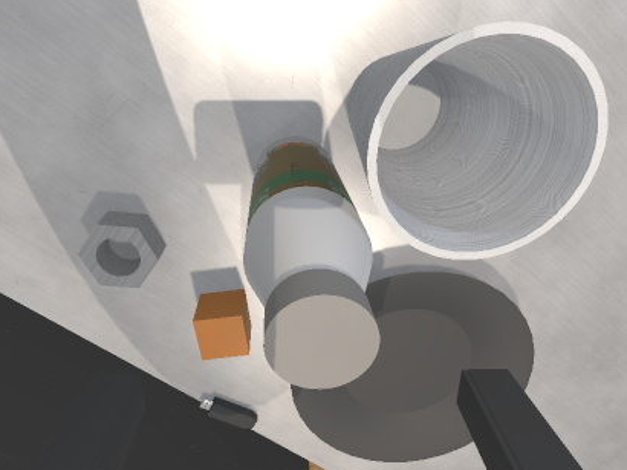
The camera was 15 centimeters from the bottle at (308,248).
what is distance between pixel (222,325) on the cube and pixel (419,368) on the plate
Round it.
18 centimeters
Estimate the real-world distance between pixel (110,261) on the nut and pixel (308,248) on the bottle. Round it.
20 centimeters
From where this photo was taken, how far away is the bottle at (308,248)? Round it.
15 centimeters
